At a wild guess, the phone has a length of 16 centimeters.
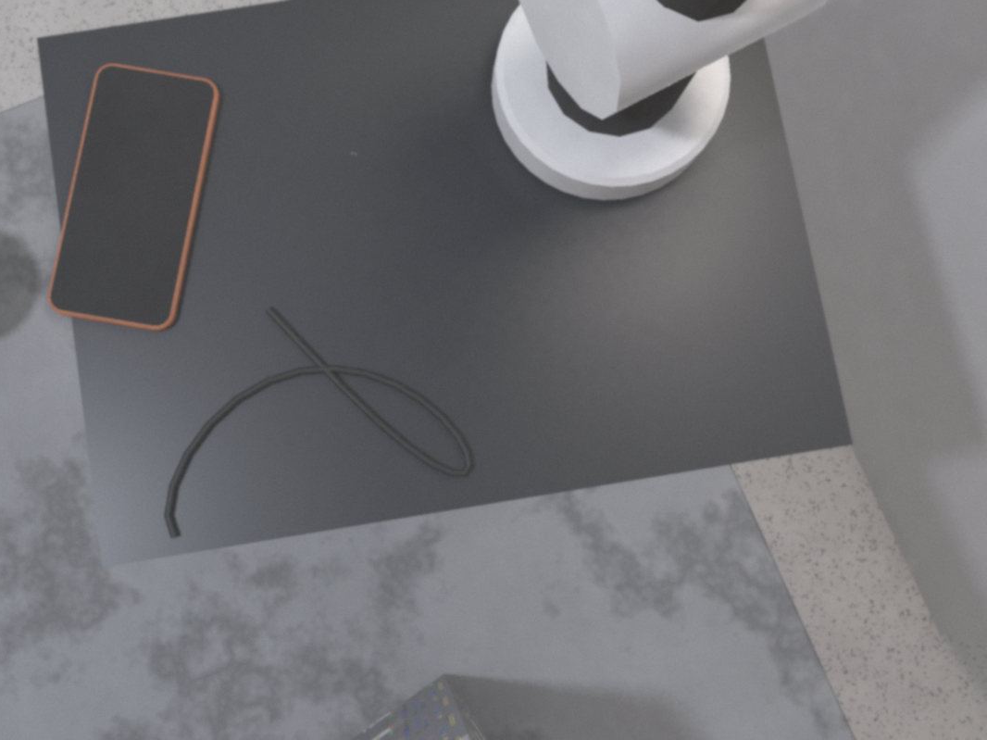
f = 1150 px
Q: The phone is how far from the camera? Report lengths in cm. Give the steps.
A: Physical size ≈ 15.7 cm
Endpoints: (108, 322), (158, 72)
Apparent size = sqrt((158 - 108)^2 + (322 - 72)^2) = 255 px
Depth = focal length * physical size / apparent size = 1150 * 15.7 / 255 = 70.8 cm
